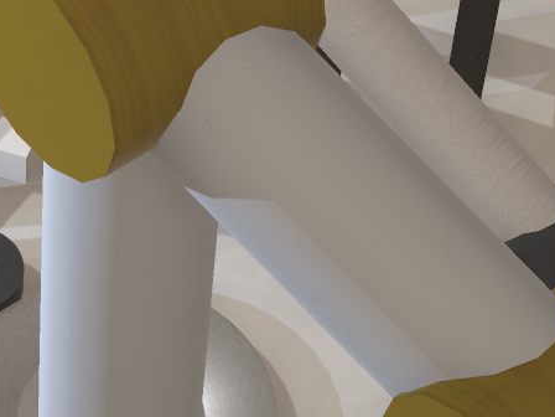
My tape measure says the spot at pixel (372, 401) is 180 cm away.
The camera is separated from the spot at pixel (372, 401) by 180 cm.
